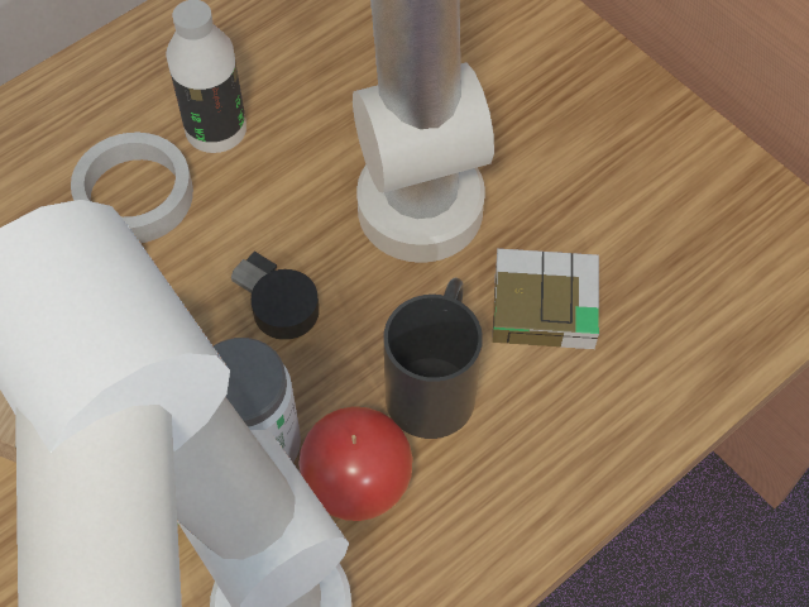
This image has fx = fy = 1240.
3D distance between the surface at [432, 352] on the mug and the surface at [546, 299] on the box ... 10 cm
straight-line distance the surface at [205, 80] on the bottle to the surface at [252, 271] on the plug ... 16 cm
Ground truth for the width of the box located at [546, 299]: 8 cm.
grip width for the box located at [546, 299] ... 8 cm
